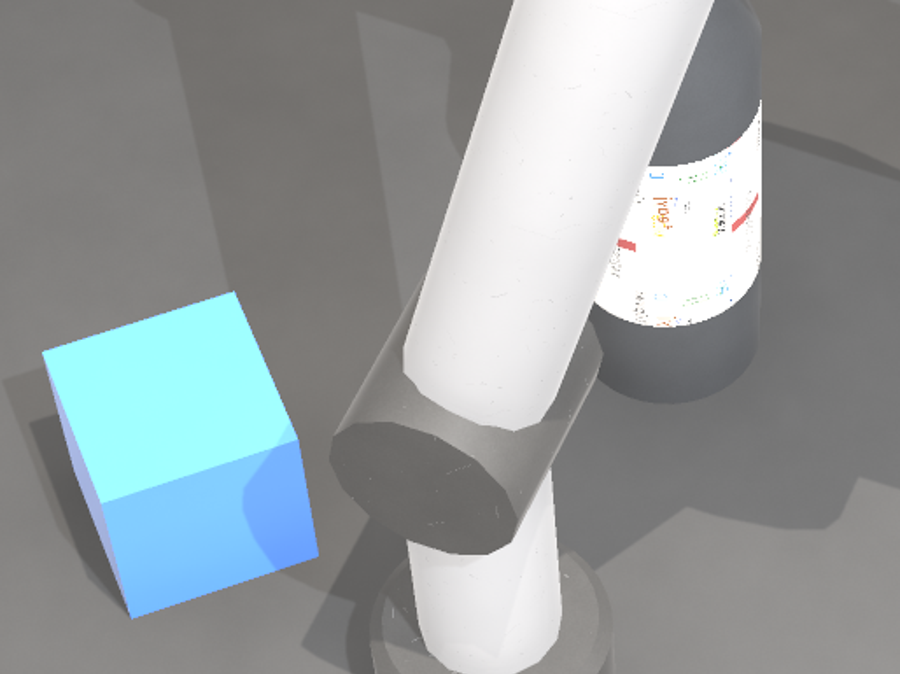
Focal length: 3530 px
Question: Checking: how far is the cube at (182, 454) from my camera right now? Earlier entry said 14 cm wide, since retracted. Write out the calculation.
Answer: Actual size ≈ 6.4 cm
Opposite edges: (81, 487), (287, 418)
Size in the image = sqrt((287 - 81)^2 + (487 - 418)^2) = 217 px
Distance from the camera = focal length * actual size / size in the image = 3530 * 6.4 / 217 = 104.1 cm
